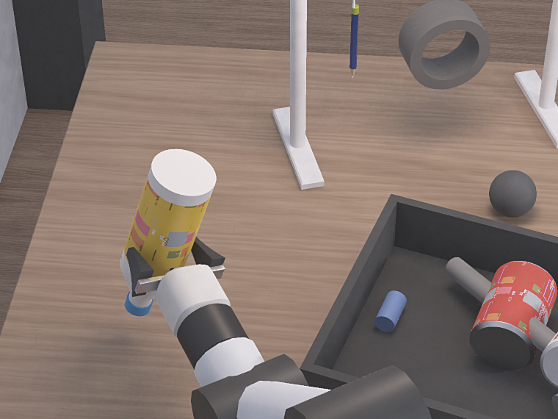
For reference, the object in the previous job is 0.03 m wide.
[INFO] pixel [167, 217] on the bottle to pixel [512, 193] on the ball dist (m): 0.5
